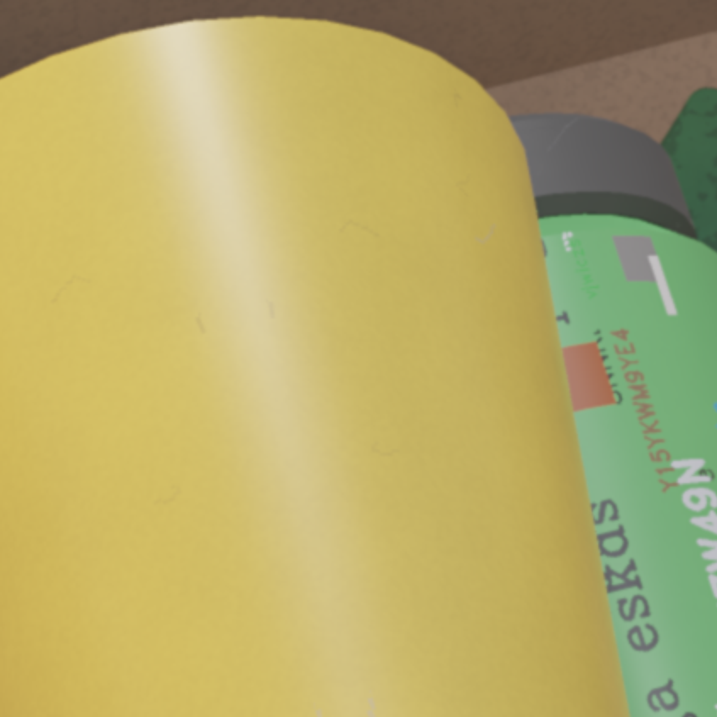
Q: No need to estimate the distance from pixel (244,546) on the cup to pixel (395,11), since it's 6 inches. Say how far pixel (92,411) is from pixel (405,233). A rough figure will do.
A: 1 inch
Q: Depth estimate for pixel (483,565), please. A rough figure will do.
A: 10 inches
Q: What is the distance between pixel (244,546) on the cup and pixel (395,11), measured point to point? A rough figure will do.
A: 6 inches
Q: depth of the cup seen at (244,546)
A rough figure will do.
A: 10 inches
